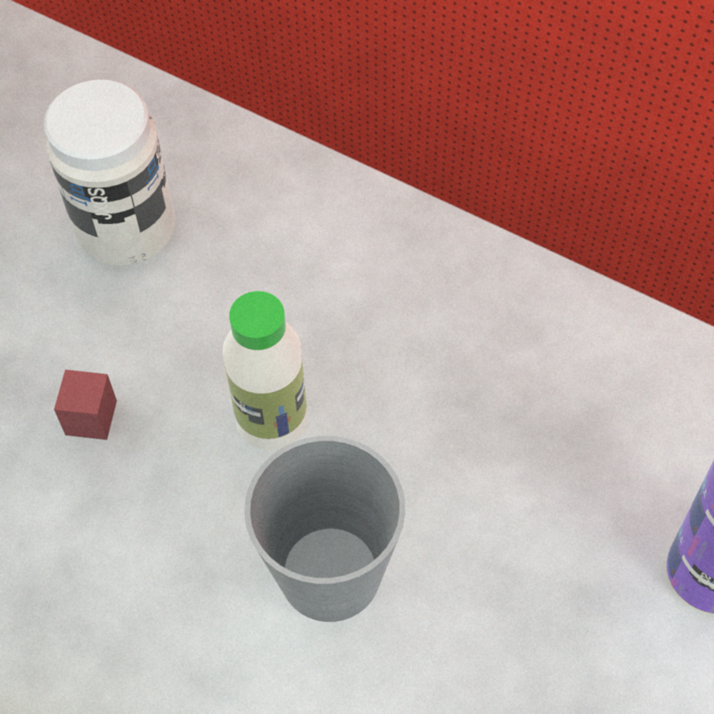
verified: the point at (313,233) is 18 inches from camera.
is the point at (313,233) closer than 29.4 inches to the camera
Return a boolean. True
